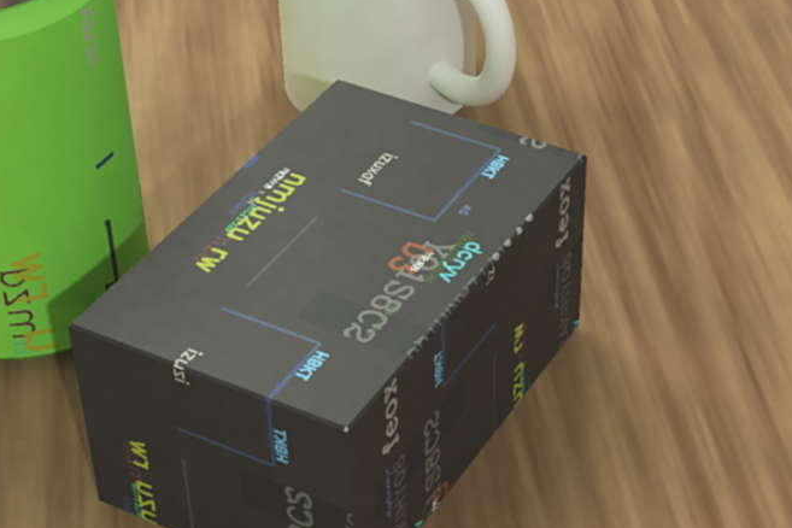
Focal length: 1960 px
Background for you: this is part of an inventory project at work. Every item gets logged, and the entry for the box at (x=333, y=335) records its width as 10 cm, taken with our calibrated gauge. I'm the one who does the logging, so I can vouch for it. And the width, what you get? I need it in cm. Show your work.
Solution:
Actual size ≈ 10.0 cm (given)
So the width is 10.0 cm.
